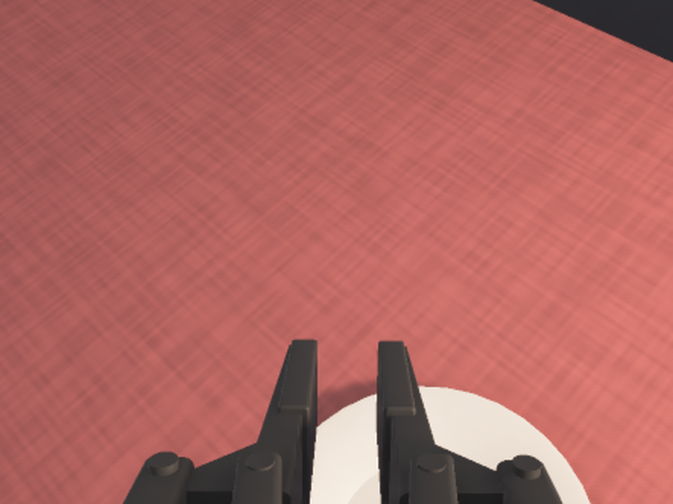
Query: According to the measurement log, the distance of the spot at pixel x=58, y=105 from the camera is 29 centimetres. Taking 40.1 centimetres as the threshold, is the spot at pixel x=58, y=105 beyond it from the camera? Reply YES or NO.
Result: NO
